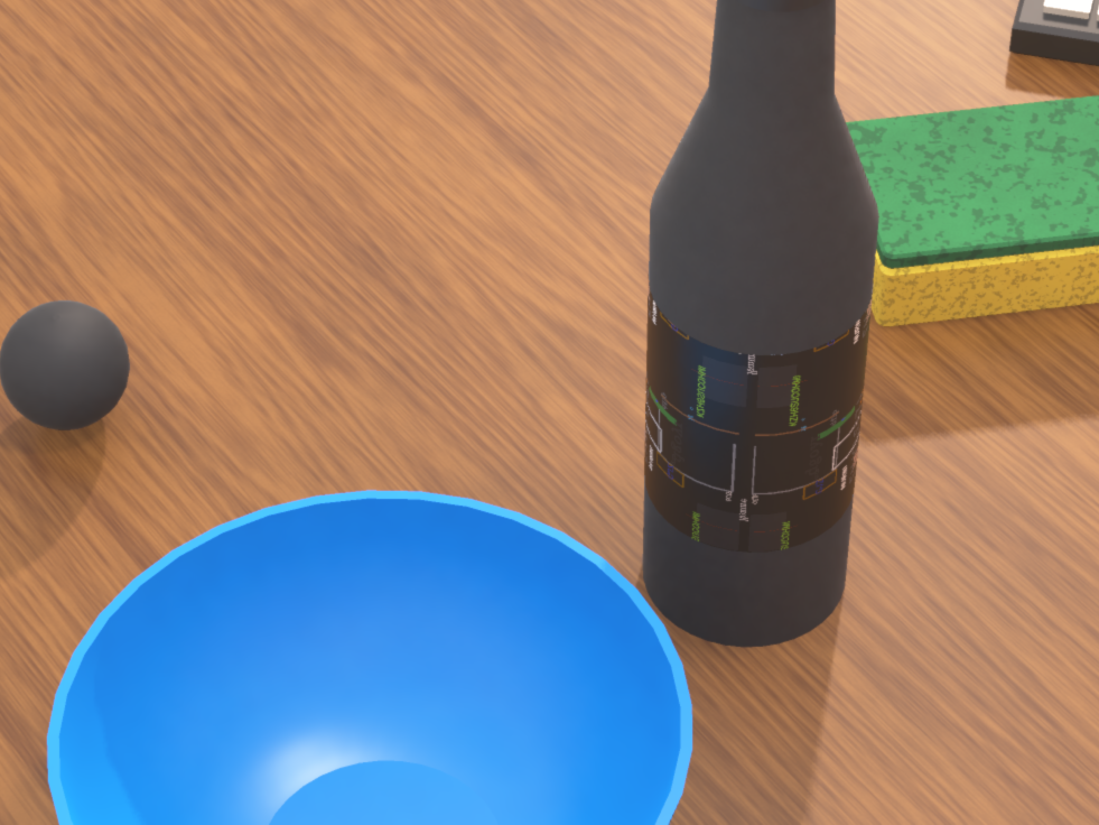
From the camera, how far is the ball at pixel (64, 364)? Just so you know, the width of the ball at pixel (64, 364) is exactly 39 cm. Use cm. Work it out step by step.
39 cm can't be right, so I'll go by the picture.
Real size ≈ 3.9 cm
Edge pixels: (5, 394), (122, 336)
Size in pixels = √((122 - 5)² + (394 - 336)²) = 131 px
Focal length ≈ 2920 px
Depth = focal length × real size / size in pixels = 2920 × 3.9 / 131 = 86.9 cm
